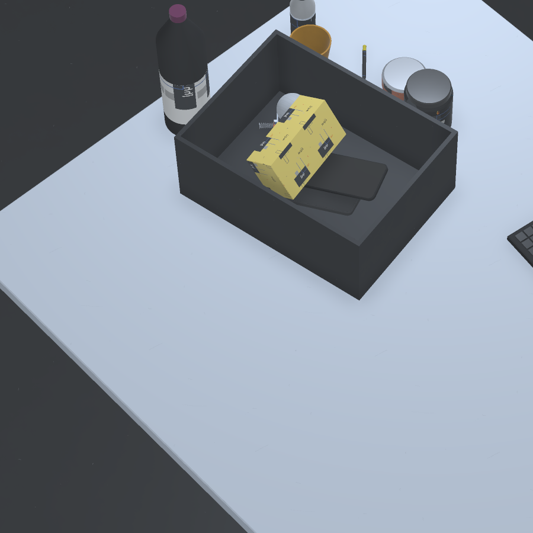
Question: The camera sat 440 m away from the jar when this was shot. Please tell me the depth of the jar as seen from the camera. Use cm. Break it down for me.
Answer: 440 m can't be right, so I'll go by the picture.
True span ≈ 9.2 cm
Endpoints: (408, 78), (452, 103)
Apparent span = √((452 - 408)² + (103 - 78)²) = 51 px
Focal length ≈ 2400 px
Distance = focal length · true span / apparent span = 2400 · 9.2 / 51 = 432.9 cm
